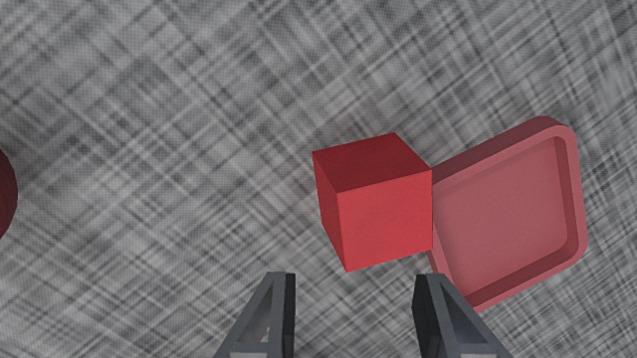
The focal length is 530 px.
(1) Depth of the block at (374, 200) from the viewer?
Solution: 225 mm
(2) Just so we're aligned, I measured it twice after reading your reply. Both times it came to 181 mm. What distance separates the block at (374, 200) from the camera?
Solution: 181 mm
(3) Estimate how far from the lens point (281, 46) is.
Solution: 183 mm
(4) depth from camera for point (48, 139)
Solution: 177 mm
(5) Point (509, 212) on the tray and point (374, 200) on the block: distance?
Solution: 94 mm
